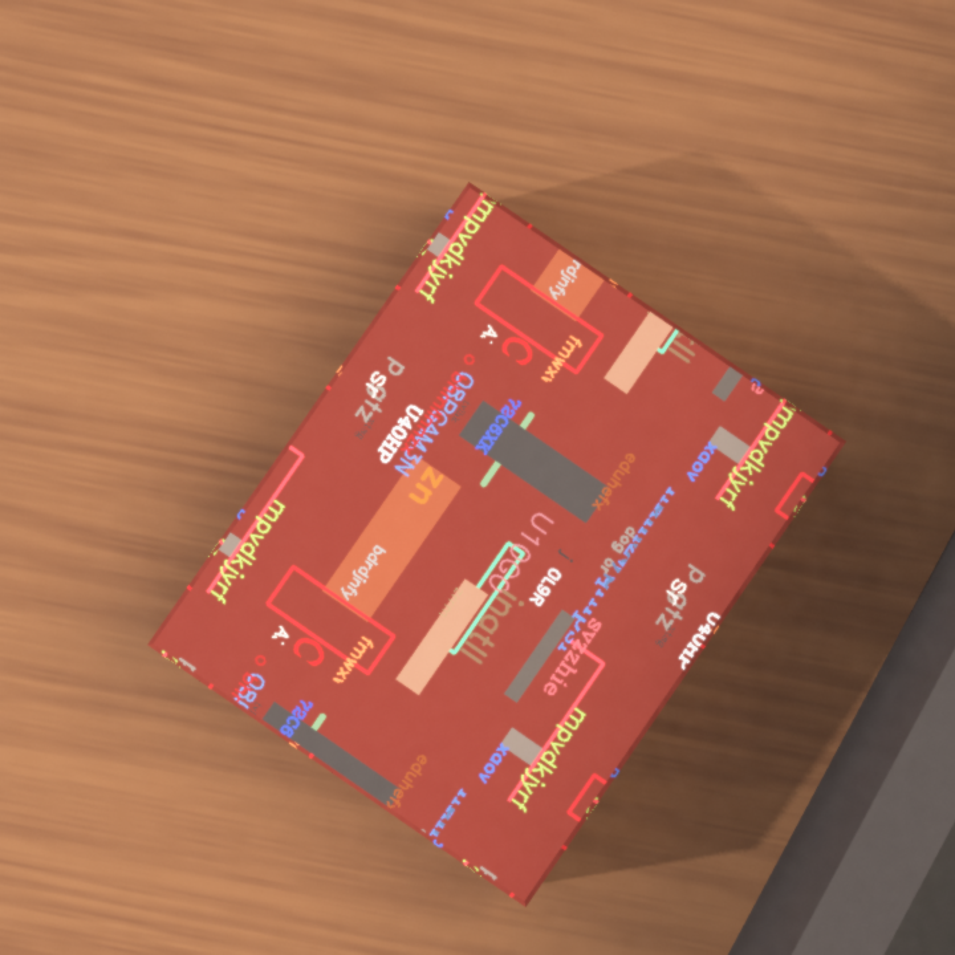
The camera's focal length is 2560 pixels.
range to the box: 16.2 inches
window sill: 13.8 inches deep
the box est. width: 2.9 inches
